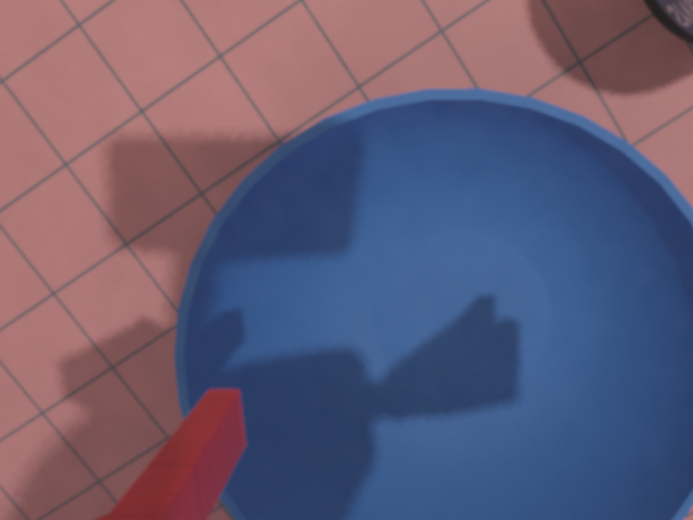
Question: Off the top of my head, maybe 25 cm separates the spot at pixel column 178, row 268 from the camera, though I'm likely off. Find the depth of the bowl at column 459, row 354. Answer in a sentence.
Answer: The depth at the bowl at column 459, row 354 is 27.2 cm.

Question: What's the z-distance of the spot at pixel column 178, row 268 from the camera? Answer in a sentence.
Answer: In camera coordinates, the spot at pixel column 178, row 268 has a depth of 28.8 cm.

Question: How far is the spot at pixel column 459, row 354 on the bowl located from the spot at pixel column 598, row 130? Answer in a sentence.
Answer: Taking depth into account, the spot at pixel column 459, row 354 on the bowl and the spot at pixel column 598, row 130 are 11.2 cm apart.

